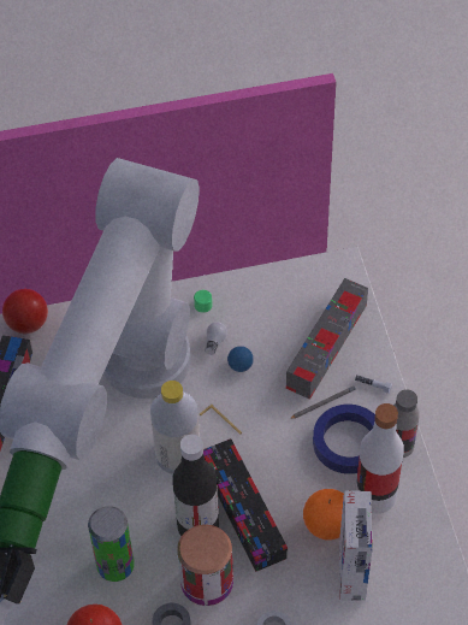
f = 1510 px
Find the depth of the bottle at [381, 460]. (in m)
2.06
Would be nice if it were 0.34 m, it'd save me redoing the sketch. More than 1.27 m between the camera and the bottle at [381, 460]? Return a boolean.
True
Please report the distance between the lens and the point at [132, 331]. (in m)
2.2
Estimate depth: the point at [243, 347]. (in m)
2.3
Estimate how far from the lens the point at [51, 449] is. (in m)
2
